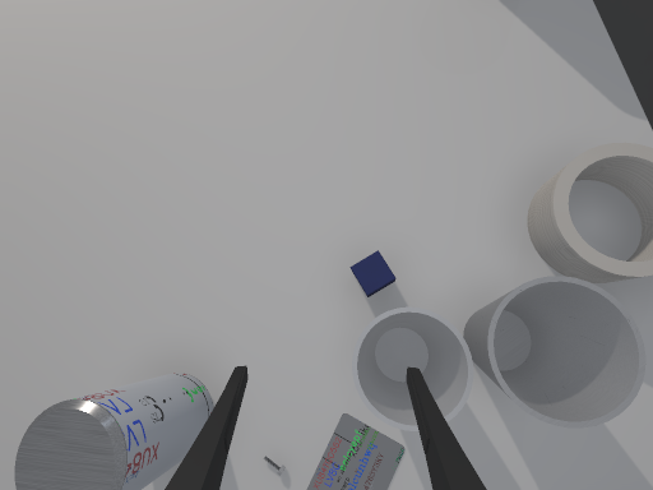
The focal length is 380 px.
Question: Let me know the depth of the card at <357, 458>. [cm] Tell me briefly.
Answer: About 29.9 centimetres from the camera.

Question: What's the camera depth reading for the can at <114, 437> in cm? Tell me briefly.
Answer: That's 20.6 centimetres.

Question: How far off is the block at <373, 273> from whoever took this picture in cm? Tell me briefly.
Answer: About 30 centimetres from the camera.

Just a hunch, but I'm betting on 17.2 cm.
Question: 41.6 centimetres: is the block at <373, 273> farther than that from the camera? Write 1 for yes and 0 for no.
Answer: 0

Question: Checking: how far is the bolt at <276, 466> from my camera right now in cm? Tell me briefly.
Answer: The camera is 30.1 centimetres from the bolt at <276, 466>.

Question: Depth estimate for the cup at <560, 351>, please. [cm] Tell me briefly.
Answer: About 25.7 centimetres from the camera.

